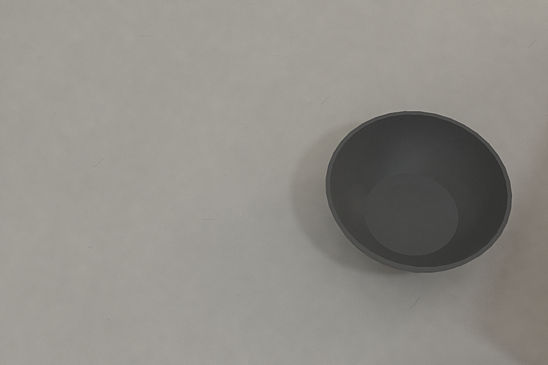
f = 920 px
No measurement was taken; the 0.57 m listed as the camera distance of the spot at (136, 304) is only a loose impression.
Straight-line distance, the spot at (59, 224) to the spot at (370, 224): 0.226 m.
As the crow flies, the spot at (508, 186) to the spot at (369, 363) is 0.156 m.
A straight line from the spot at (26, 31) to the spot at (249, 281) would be 0.294 m long.
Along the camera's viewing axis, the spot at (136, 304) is 0.636 m out.
